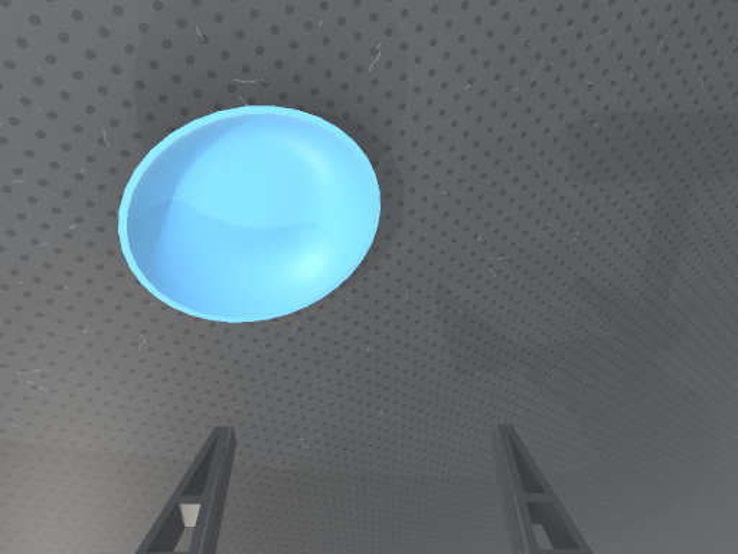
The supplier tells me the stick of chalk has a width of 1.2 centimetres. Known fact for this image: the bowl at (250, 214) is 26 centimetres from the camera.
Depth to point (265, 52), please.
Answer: approx. 22 centimetres
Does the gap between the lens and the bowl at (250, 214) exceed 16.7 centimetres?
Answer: yes
